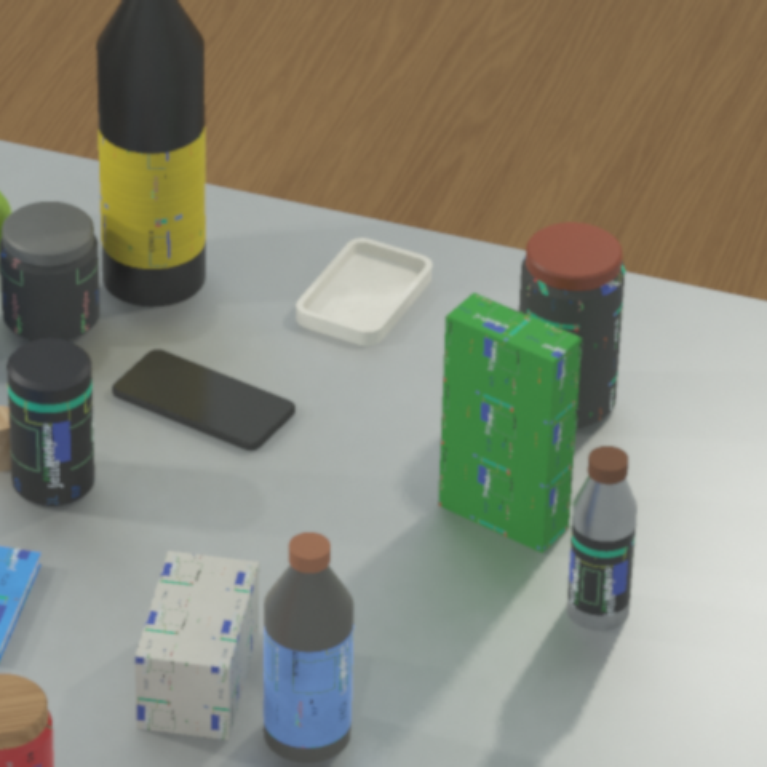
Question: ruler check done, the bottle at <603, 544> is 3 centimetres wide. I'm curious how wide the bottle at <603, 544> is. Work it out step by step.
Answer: Actual size = 3.0 cm (from the question)
Answer: 3.0 cm
